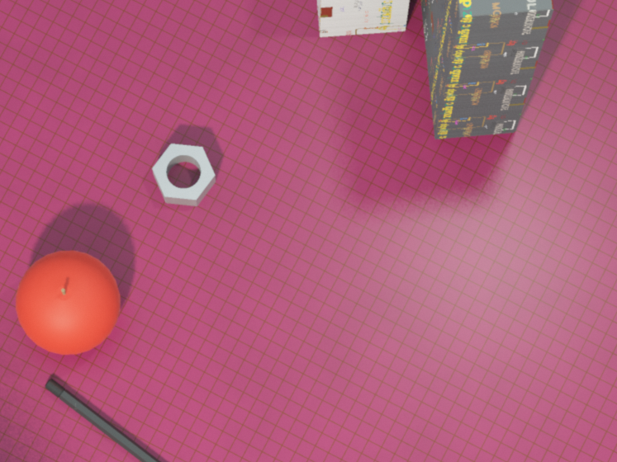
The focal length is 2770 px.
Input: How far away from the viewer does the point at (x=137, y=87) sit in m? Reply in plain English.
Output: The distance between the lens and the point at (x=137, y=87) is 1.98 metres.
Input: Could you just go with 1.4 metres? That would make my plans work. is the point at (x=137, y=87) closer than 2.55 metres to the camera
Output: Yes.
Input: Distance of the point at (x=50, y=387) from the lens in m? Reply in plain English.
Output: The point at (x=50, y=387) is at a depth of 1.93 metres.
